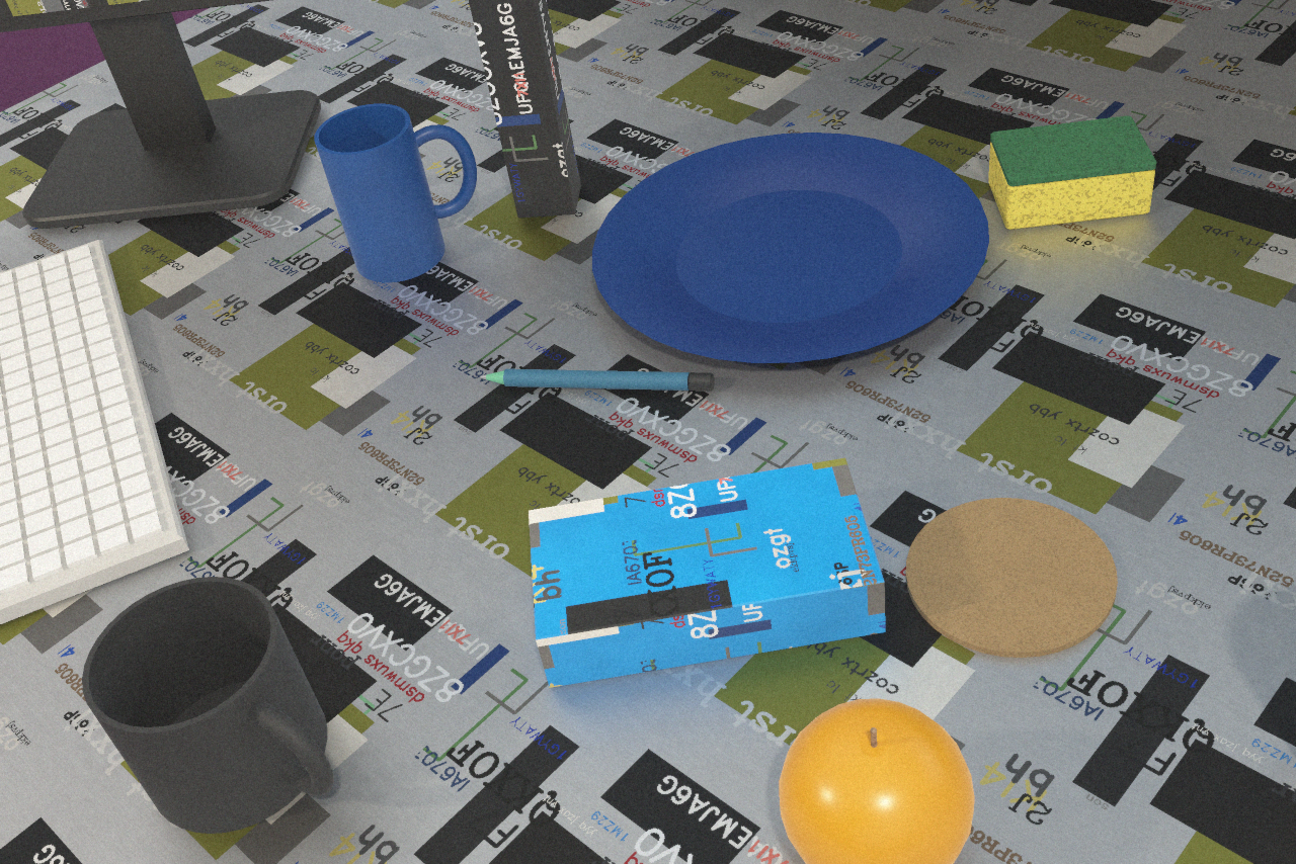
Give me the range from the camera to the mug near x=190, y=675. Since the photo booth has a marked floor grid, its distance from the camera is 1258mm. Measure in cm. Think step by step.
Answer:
Distance from the camera ≈ 125.8 cm (as stated)
No estimate is needed, so the answer is 125.8 cm.
